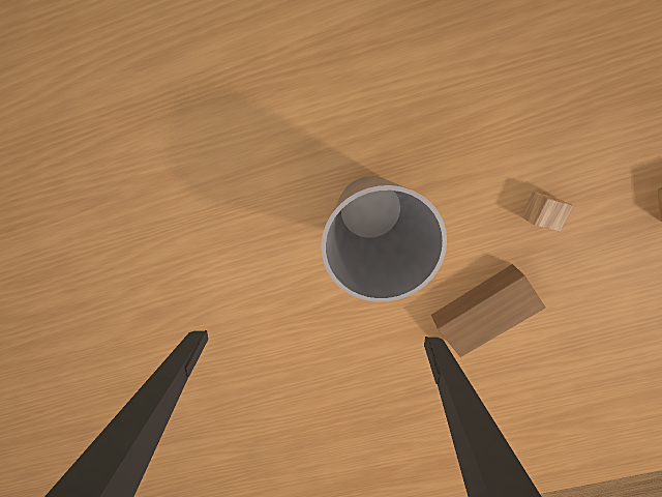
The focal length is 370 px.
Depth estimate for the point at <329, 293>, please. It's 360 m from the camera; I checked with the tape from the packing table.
About 360 mm, going by the photo. Is 360 m a typo?
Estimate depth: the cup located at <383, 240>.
Approximately 324 mm
